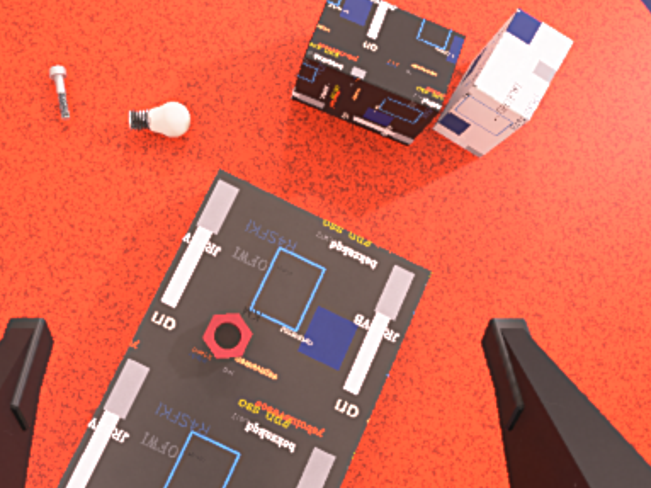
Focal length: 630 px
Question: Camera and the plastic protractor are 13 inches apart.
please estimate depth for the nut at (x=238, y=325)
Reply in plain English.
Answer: Roughly 14.7 inches.

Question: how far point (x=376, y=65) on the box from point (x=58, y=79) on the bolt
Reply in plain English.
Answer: The distance is about 8.4 inches.

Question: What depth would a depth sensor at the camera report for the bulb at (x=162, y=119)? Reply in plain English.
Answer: Roughly 16.4 inches.

